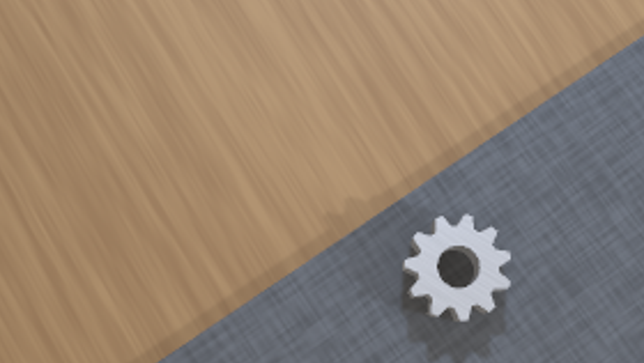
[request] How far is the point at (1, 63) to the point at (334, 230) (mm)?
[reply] Roughly 112 millimetres.
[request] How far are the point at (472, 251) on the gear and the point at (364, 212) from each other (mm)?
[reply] Roughly 35 millimetres.
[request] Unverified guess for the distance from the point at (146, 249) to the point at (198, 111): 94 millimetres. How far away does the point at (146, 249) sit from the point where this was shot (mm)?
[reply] Roughly 198 millimetres.
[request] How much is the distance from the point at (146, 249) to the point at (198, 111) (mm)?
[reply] Roughly 44 millimetres.
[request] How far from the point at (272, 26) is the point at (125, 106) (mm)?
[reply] Roughly 51 millimetres.
